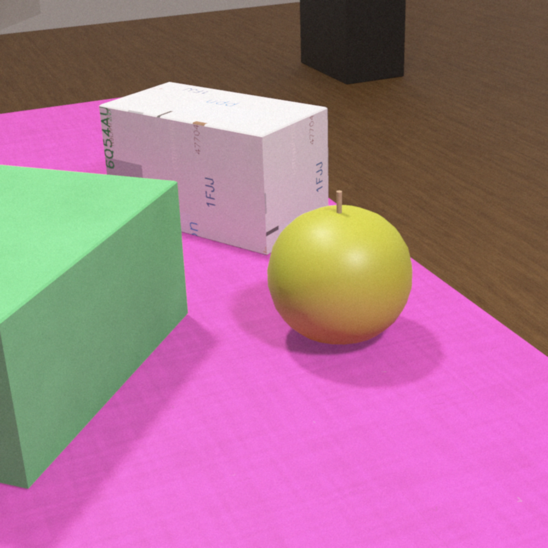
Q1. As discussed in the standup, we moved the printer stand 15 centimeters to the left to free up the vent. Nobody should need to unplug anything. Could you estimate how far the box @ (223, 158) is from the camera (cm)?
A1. It's about 53.4 centimeters away.

